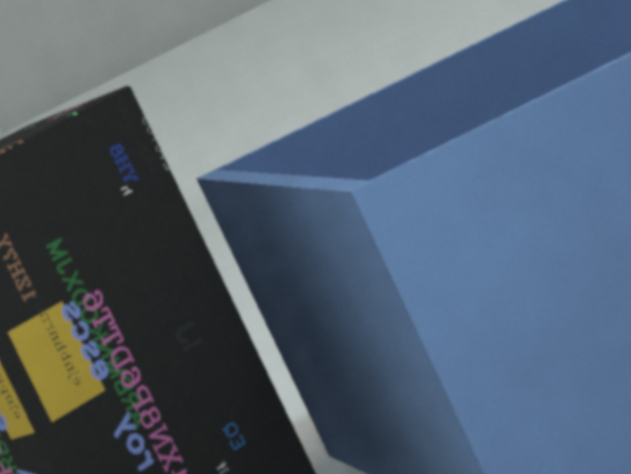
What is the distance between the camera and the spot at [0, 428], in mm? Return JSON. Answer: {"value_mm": 1191}
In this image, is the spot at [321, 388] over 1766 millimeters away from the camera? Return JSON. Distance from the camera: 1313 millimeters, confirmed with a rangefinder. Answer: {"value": false}
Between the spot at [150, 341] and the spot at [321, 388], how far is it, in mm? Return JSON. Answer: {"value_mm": 114}
